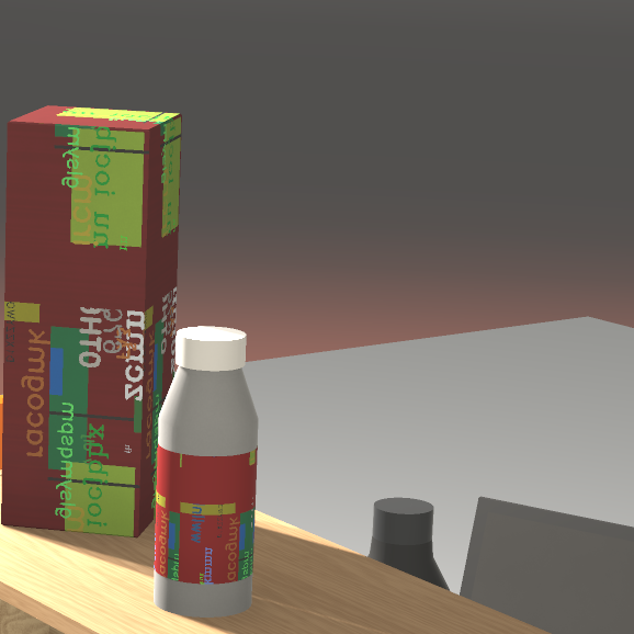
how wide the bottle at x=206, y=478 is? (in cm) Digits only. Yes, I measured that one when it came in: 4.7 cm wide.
4.7

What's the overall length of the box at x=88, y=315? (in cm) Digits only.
22.4

